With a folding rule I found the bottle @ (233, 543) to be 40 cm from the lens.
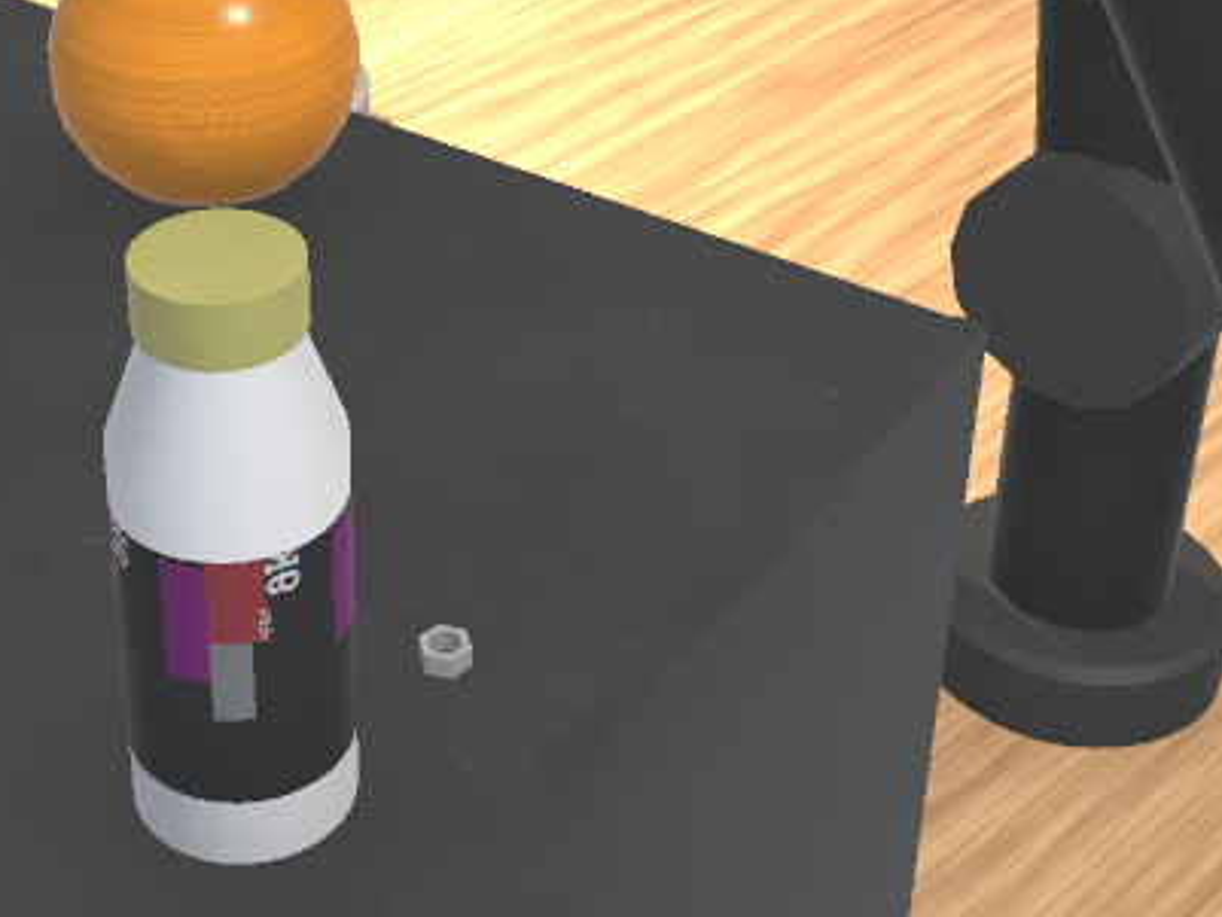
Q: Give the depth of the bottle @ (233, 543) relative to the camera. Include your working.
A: Depth = 40.0 cm, as given
No estimate is needed, so the answer is 40.0 cm.
